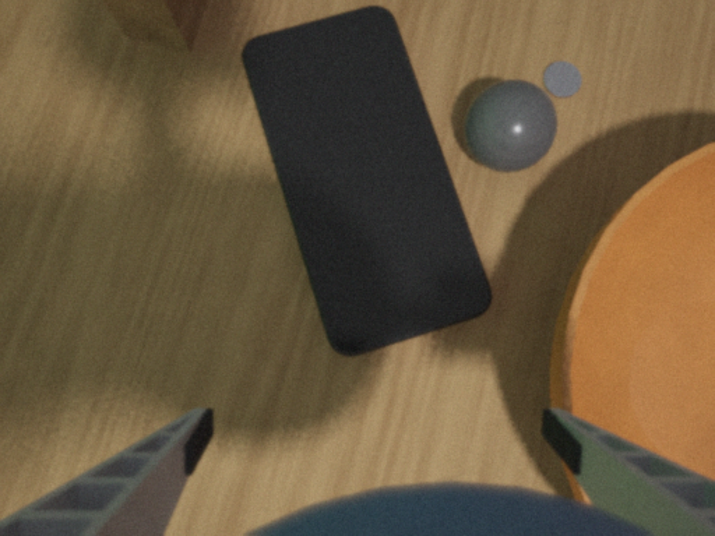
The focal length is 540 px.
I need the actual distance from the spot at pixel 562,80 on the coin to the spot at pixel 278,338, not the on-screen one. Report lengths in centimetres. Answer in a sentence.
That's roughly 18.3 cm.
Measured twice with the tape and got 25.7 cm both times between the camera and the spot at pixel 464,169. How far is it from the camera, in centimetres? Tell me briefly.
Depth: 25.7 cm.
